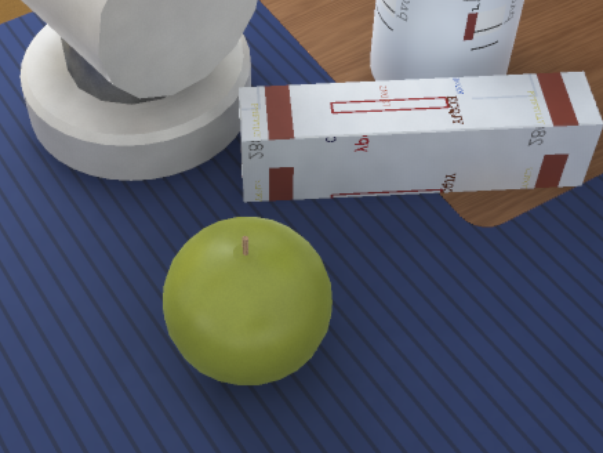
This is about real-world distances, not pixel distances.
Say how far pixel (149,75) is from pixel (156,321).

Between pixel (149,75) and pixel (156,321), the distance is 4.8 in.

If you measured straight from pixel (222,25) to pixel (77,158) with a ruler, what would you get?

As the crow flies, pixel (222,25) to pixel (77,158) is 4.2 in.

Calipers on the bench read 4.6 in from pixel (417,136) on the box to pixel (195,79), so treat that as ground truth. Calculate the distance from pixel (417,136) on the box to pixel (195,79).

From pixel (417,136) on the box to pixel (195,79) it is 4.6 in.

